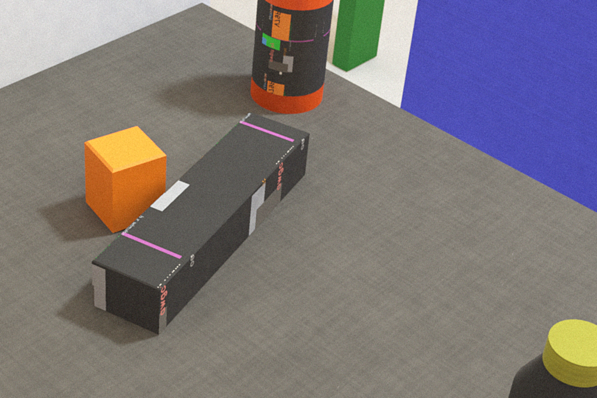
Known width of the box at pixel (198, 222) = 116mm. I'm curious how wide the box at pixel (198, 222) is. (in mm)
116mm
